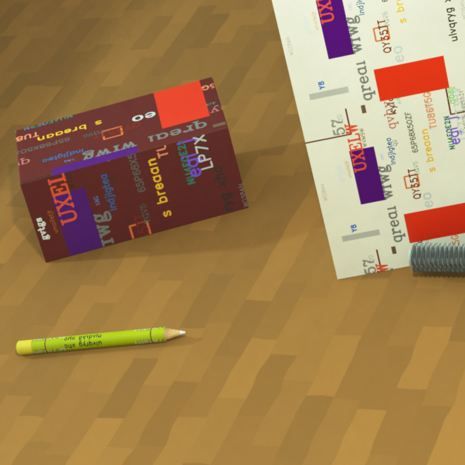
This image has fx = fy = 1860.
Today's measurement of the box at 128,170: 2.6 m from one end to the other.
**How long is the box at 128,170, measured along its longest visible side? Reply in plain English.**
It looks closer to 0.16 m, so I'd double-check that 2.6 m.

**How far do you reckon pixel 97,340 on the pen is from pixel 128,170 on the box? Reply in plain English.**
About 0.15 m, straight-line.

